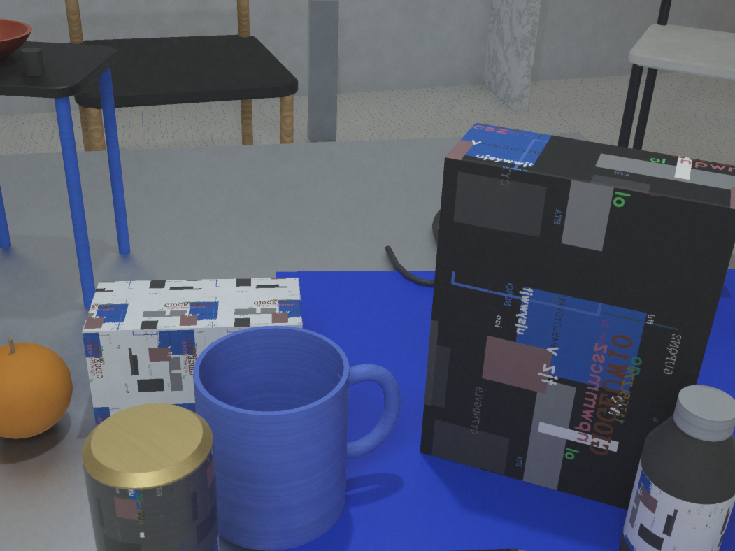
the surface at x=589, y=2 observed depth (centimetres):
342.2
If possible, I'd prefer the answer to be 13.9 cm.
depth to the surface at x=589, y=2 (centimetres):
342.2
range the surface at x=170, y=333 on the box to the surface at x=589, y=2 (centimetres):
325.7
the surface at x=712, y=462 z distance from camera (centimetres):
42.4
